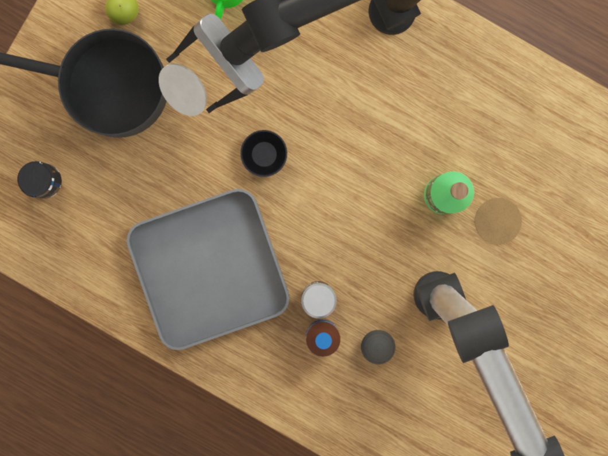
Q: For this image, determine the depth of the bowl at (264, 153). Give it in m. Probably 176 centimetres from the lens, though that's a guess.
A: about 2.95 m
